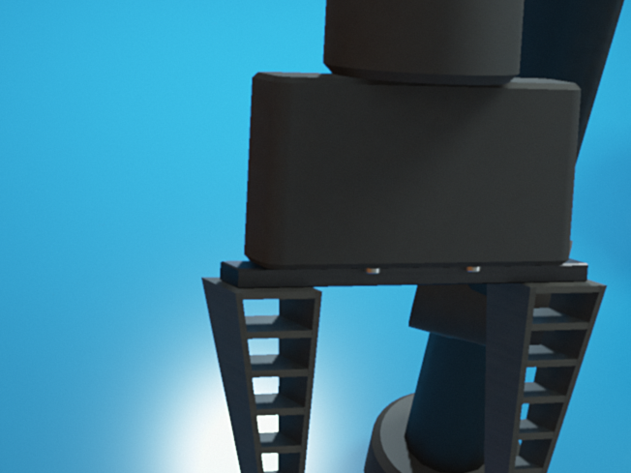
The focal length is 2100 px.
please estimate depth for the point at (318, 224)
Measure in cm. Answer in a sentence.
The depth at the point at (318, 224) is 61.7 cm.
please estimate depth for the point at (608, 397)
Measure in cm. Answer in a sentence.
Along the camera's viewing axis, the point at (608, 397) is 118.2 cm out.
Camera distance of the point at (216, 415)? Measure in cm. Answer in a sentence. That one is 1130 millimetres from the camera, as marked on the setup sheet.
Relative to the camera, the point at (216, 415) sits at a depth of 113 cm.
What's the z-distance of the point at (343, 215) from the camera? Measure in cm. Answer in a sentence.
The distance from the camera to the point at (343, 215) is 62 cm.
